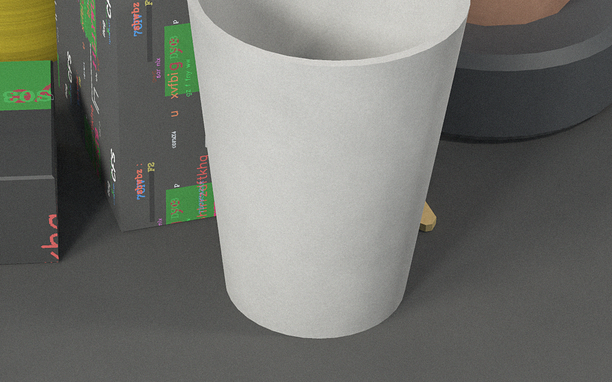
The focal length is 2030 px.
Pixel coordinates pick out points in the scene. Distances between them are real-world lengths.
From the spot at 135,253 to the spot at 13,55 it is 0.119 m.
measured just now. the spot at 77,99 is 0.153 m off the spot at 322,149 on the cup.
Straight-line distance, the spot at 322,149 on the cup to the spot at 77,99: 0.153 m.
